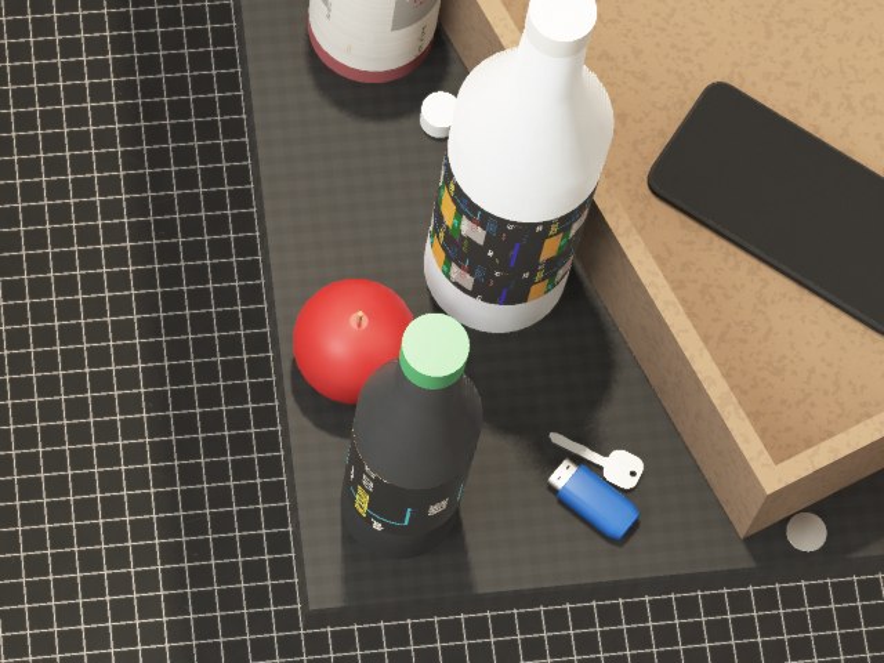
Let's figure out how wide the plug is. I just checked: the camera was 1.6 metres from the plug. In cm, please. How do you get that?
Distance from the camera ≈ 160.0 cm (given)
Opposite edges: (580, 514), (606, 482)
Size in the image = √((606 − 580)² + (514 − 482)²) = 41 px
Focal length ≈ 3230 px
Physical size = distance from the camera × size in the image / focal length = 160.0 × 41 / 3230 = 2.0 cm
